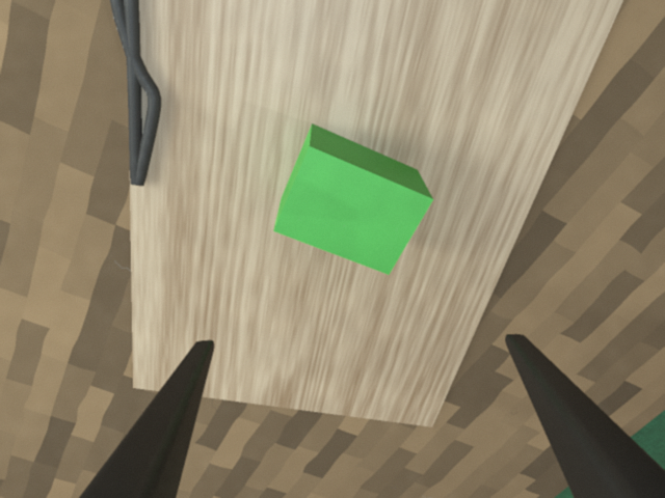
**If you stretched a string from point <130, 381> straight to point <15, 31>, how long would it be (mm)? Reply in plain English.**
Roughly 205 millimetres in a straight line.

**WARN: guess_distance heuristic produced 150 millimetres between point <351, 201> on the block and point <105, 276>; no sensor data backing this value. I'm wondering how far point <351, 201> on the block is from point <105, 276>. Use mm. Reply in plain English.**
Approximately 154 millimetres.

